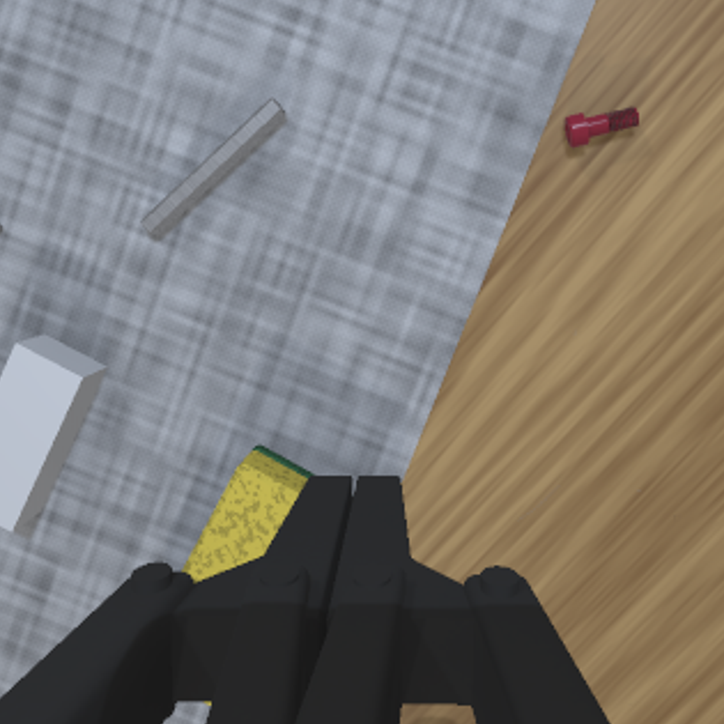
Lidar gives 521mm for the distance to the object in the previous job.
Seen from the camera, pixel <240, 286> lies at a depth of 281mm.
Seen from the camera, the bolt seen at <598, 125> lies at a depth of 238mm.
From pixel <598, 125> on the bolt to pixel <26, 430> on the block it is 255mm.
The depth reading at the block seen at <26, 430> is 286mm.
